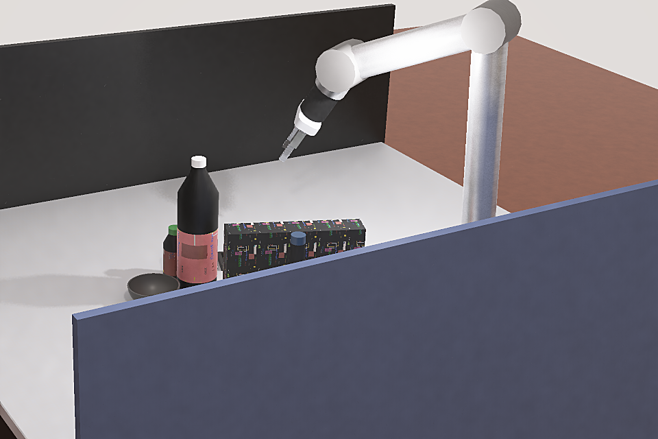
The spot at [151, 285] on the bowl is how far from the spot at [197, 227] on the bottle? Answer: Approx. 0.18 m
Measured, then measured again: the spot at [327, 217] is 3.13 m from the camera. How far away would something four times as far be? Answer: 12.52 m
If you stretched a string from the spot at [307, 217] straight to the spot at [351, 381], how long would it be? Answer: Approx. 1 m
